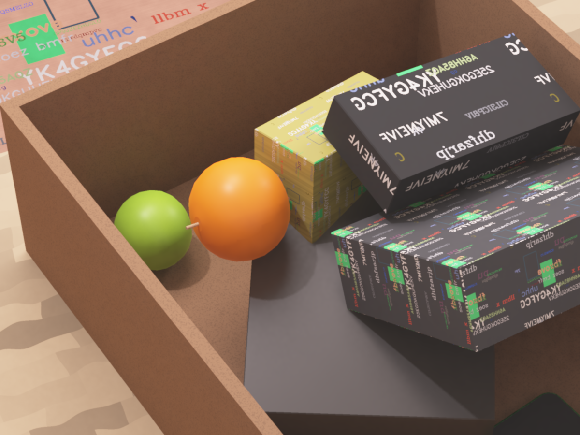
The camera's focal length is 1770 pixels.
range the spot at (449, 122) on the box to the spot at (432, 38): 0.25 m.
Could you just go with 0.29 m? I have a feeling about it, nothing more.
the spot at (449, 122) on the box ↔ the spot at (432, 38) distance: 0.25 m.
